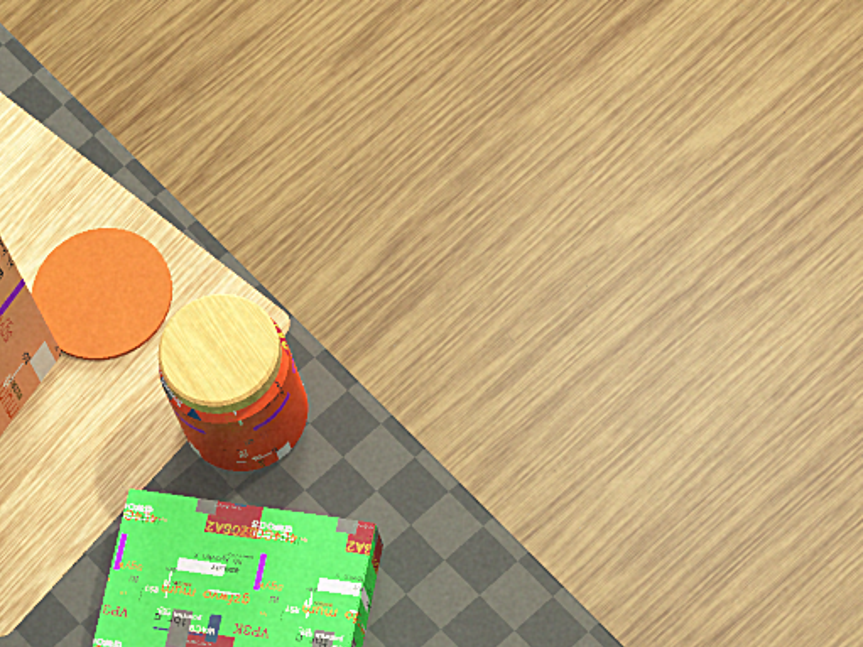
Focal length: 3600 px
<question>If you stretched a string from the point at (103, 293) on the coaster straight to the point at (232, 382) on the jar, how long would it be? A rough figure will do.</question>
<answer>My estimate is 17 cm.</answer>
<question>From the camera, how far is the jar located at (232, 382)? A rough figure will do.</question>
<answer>Around 202 cm.</answer>
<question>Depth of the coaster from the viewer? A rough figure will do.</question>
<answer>Approximately 216 cm.</answer>
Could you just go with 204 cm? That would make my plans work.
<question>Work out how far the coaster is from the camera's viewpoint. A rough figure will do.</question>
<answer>The depth is 216 cm.</answer>
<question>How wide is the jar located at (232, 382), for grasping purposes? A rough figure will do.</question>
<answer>Something like 7 cm.</answer>
